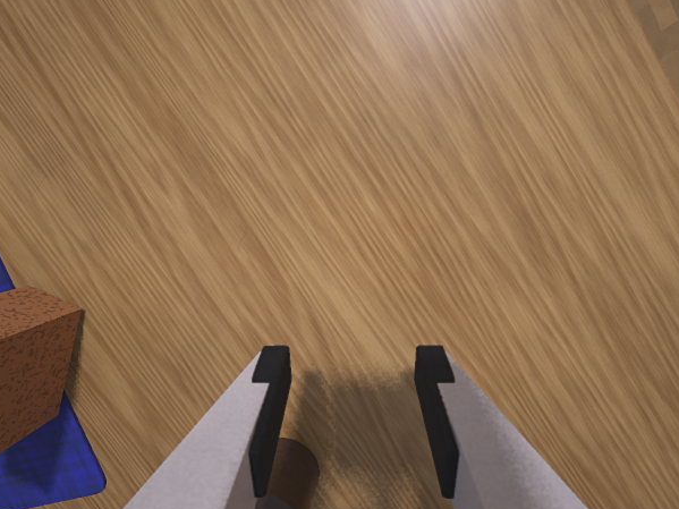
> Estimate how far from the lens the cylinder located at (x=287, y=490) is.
6.2 in.
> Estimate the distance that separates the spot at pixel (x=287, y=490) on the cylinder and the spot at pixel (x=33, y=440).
6.4 in.
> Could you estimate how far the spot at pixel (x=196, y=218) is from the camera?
6.8 in.
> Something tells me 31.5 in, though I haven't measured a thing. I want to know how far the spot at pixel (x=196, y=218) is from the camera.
6.8 in.
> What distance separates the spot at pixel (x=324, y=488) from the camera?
7.4 in.
